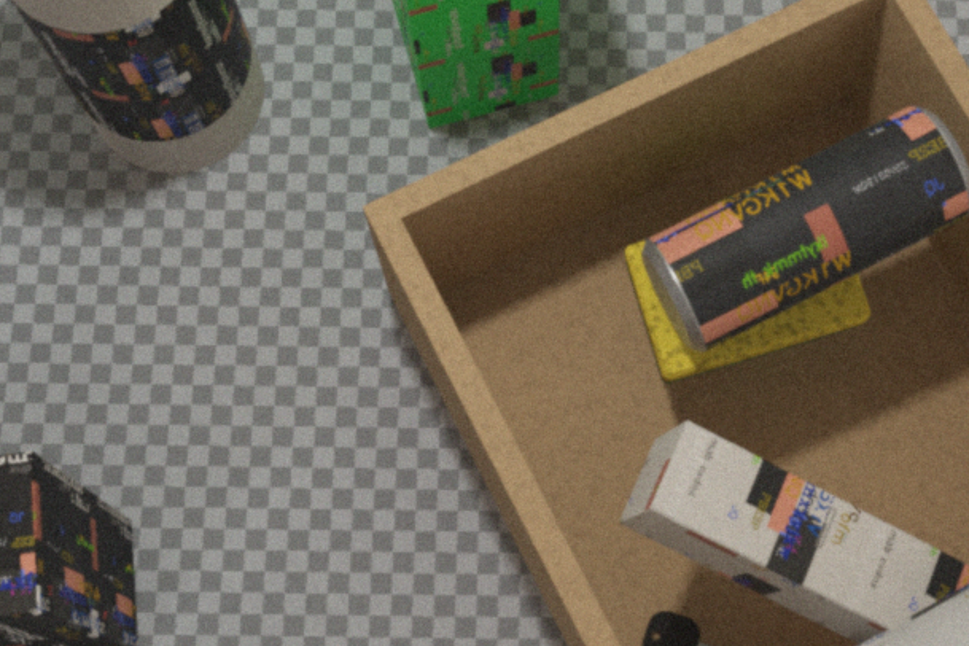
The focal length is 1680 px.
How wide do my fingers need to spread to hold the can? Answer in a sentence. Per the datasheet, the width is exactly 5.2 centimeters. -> Edge to edge, the can spans 5.2 centimeters.
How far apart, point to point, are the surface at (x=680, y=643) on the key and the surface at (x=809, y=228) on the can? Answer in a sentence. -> The distance from the surface at (x=680, y=643) on the key to the surface at (x=809, y=228) on the can is 20.9 centimeters.
